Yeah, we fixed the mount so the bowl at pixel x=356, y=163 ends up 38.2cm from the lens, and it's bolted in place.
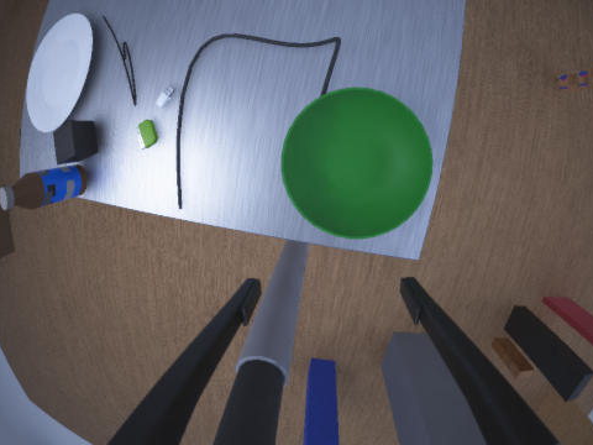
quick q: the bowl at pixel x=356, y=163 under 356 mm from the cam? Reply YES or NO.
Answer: NO
